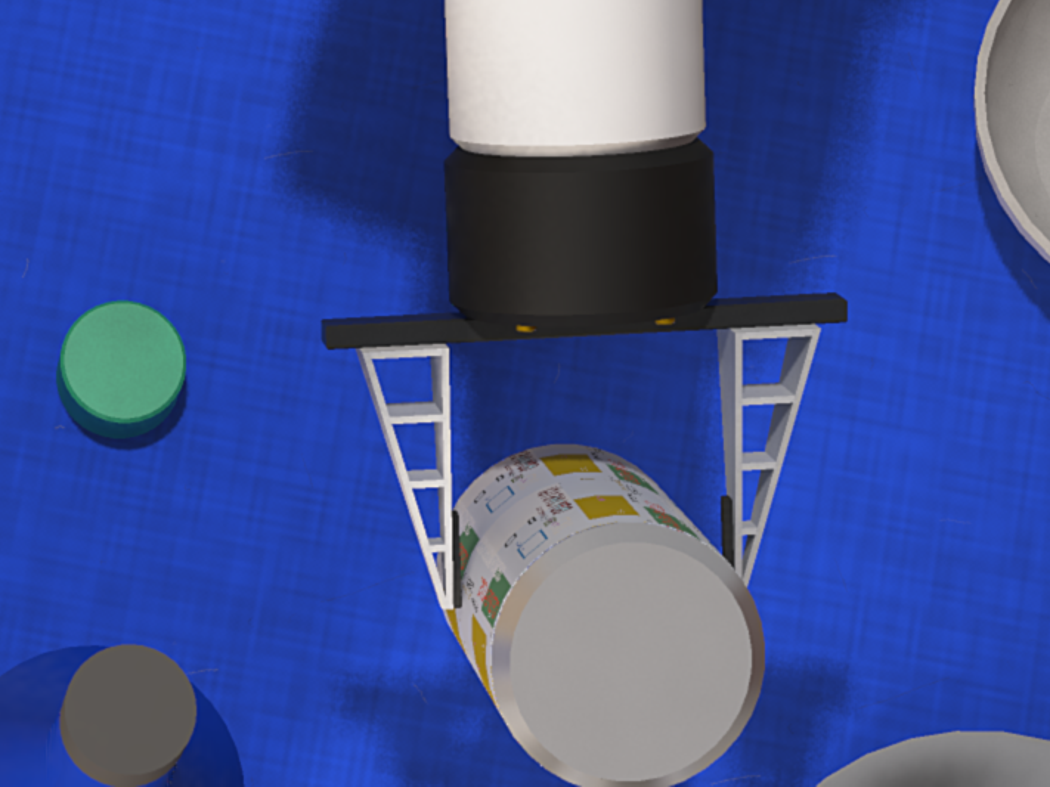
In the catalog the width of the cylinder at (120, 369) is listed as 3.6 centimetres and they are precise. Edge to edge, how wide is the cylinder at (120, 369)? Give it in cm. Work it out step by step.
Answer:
Actual size = 3.6 cm (given)
There's nothing to calculate: the width is 3.6 cm.
